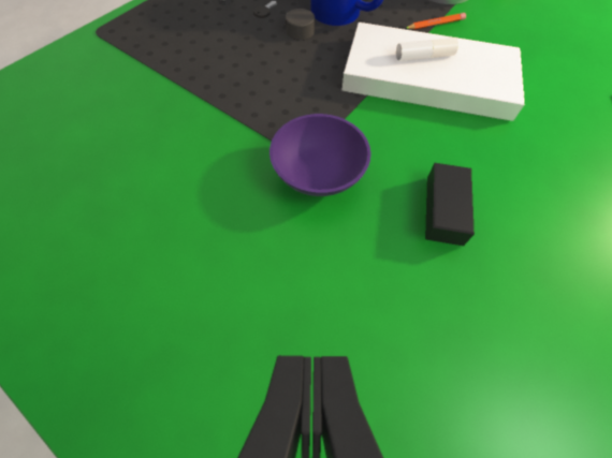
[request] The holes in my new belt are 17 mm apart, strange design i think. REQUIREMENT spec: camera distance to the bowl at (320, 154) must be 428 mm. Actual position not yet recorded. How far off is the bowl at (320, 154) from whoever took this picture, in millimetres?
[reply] 355
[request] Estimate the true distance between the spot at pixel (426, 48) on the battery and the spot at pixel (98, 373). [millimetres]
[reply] 427
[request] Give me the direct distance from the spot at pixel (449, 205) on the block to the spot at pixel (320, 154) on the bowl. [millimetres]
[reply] 131
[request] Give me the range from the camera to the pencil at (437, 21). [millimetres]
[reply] 458
